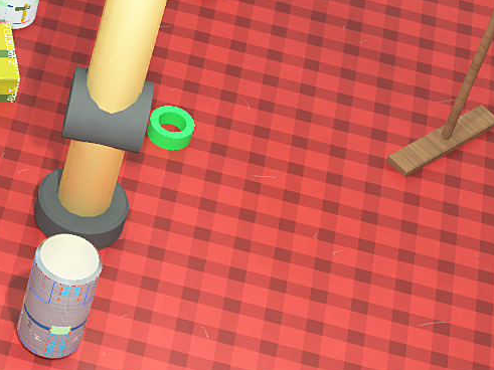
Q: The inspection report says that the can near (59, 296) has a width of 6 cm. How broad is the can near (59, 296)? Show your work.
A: True span ≈ 6.0 cm (given)
There's nothing to calculate: the width is 6.0 cm.
